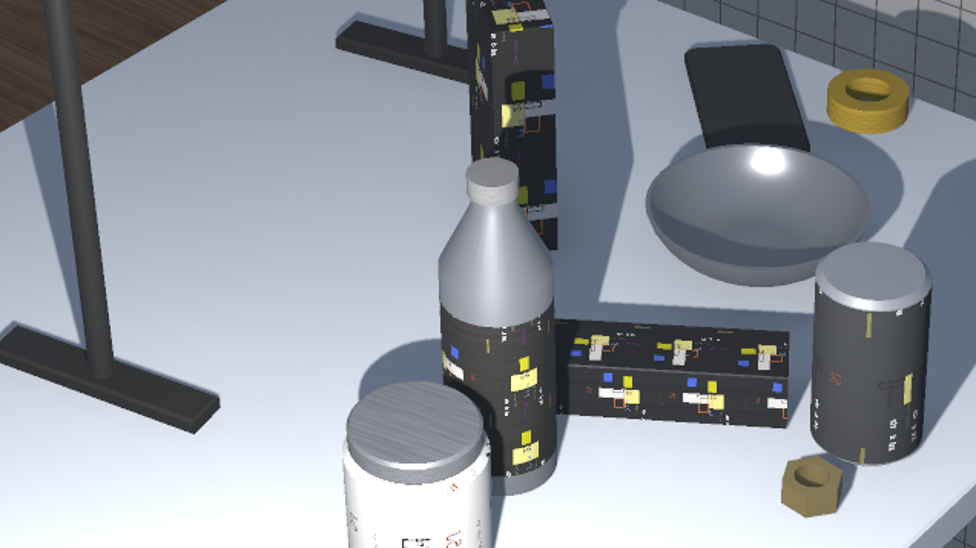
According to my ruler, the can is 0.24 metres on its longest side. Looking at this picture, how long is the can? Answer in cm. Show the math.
Actual size ≈ 24.0 cm (as stated)
No estimate is needed, so the answer is 24.0 cm.
